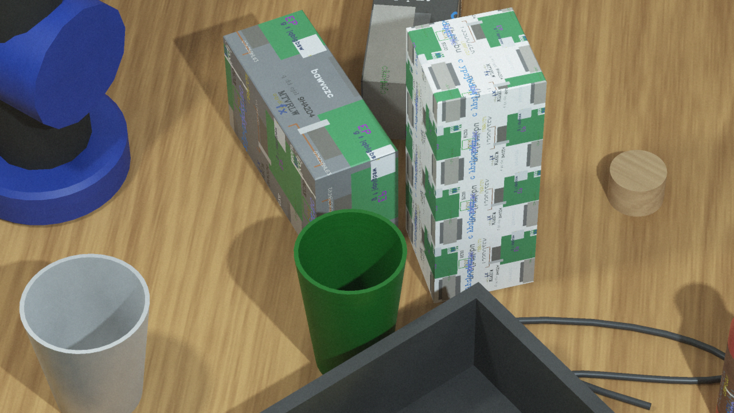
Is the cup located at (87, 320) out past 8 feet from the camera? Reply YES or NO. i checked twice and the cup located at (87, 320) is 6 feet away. NO
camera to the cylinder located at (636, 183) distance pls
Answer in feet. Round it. 6 feet
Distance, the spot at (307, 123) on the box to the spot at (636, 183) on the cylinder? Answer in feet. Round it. 1 foot
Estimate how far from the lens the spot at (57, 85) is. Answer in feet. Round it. 6 feet
